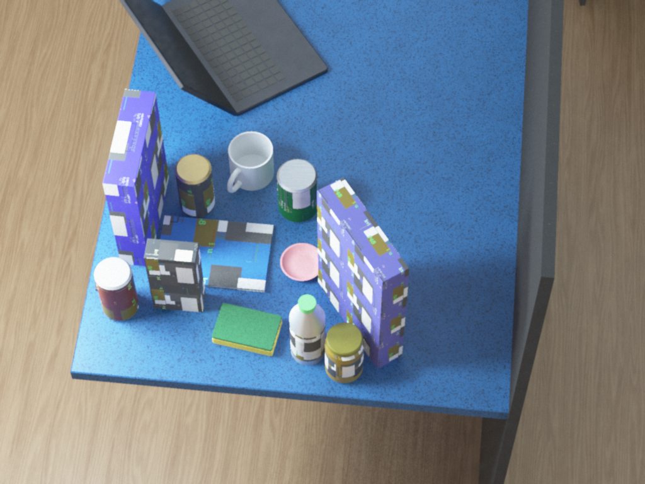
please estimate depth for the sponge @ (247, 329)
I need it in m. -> 2.81 m.
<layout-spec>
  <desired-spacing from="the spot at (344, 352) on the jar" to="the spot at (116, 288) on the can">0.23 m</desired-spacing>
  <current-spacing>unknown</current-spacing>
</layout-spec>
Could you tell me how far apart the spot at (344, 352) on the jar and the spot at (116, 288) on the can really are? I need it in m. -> 0.41 m.
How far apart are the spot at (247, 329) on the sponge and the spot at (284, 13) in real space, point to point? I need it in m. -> 0.73 m.
